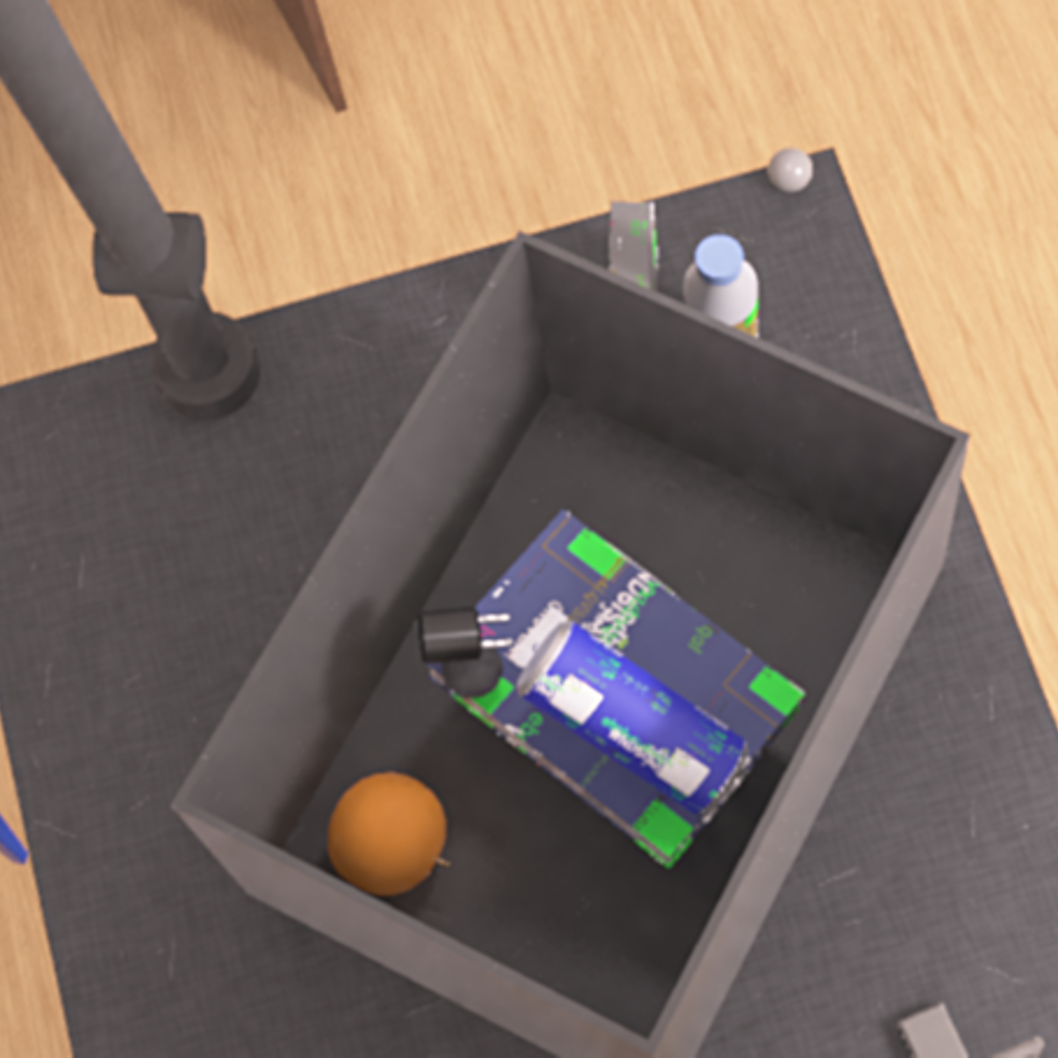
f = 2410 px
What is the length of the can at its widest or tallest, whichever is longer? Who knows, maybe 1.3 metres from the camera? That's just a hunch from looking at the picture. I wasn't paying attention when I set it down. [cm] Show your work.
Distance ≈ 139.3 cm
Edges: (535, 651), (731, 785)
Size in pixels = √((731 − 535)² + (785 − 651)²) = 237 px
Actual size = distance × size in pixels / focal length = 139.3 × 237 / 2410 = 13.7 cm
